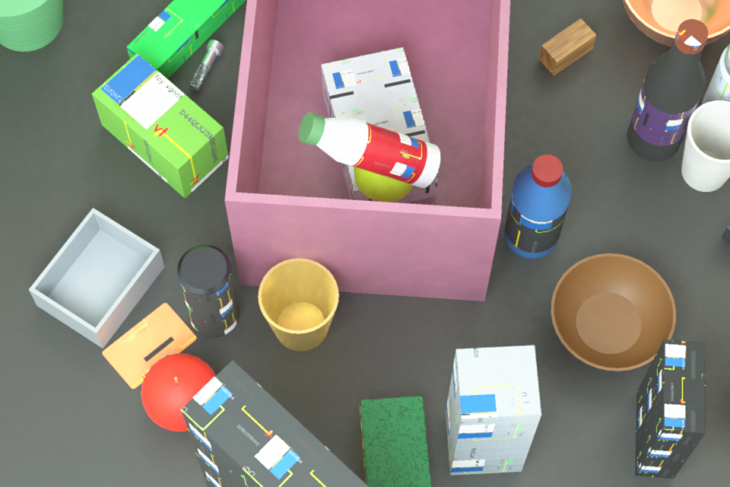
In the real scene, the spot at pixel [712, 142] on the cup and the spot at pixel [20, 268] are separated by 2.5 ft, point to point.
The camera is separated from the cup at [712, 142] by 5.9 ft.
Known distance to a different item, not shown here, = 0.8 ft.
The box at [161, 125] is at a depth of 5.7 ft.
